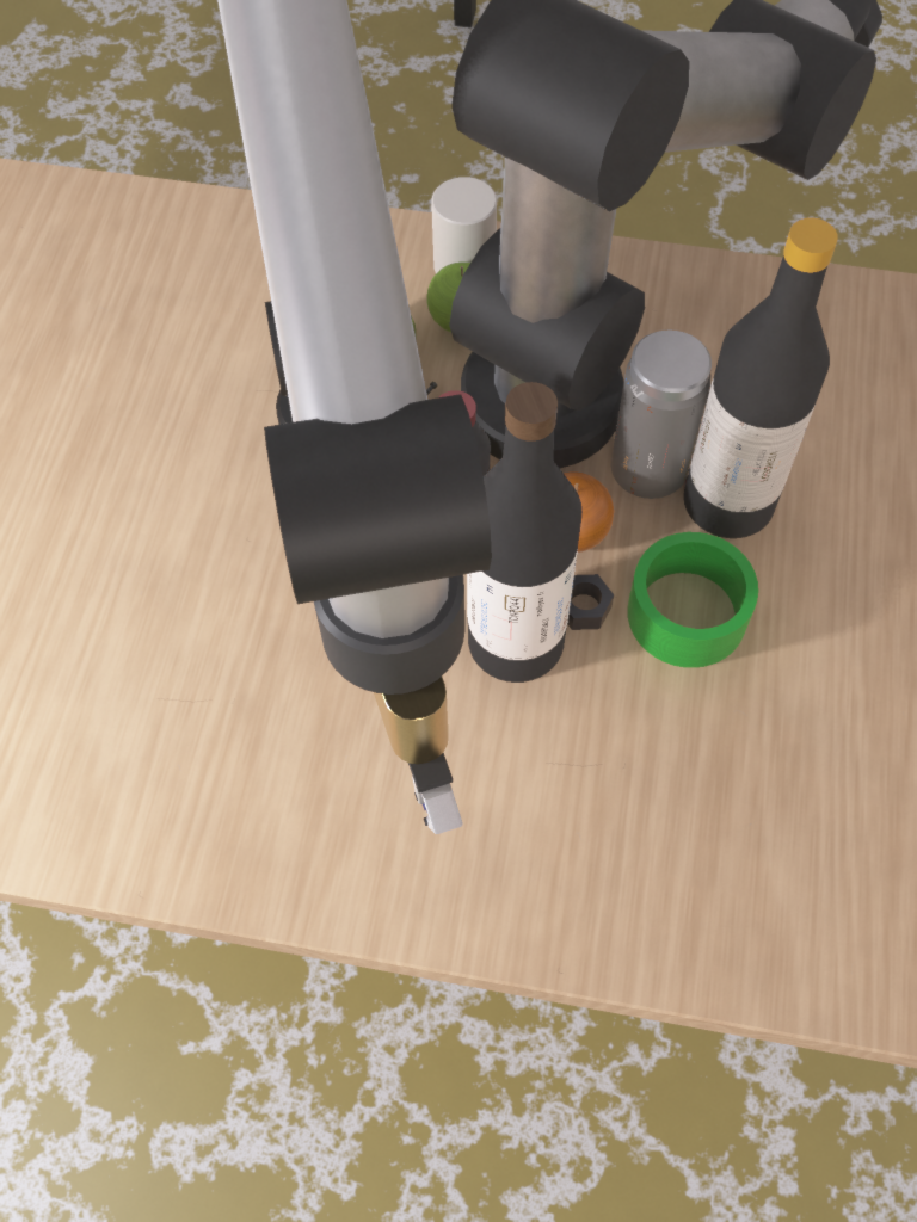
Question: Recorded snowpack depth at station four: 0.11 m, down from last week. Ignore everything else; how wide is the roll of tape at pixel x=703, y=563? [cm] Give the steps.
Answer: Depth ≈ 97.4 cm
Edge pixels: (633, 580), (749, 619)
Span in the image = √((749 − 633)² + (619 − 580)²) = 122 px
Focal length ≈ 1290 px
Real span = depth × span in the image / focal length = 97.4 × 122 / 1290 = 9.2 cm
